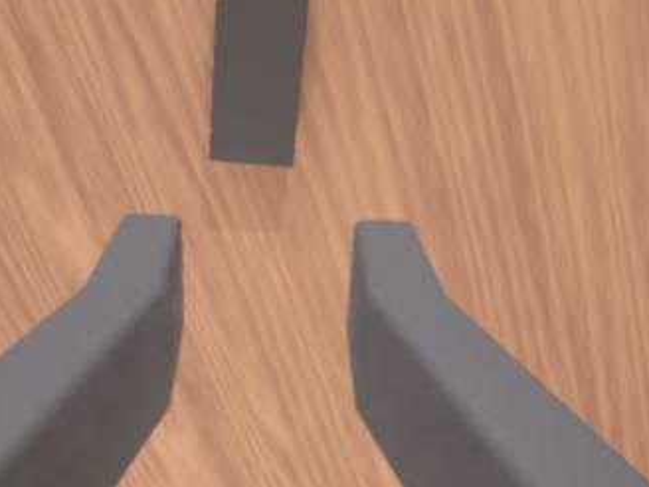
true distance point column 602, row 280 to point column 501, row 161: 9.4 cm
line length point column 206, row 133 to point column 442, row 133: 11.5 cm
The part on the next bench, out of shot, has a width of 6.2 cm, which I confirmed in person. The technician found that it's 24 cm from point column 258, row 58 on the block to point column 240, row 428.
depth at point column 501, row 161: 43.7 cm
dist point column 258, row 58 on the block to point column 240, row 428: 24 cm
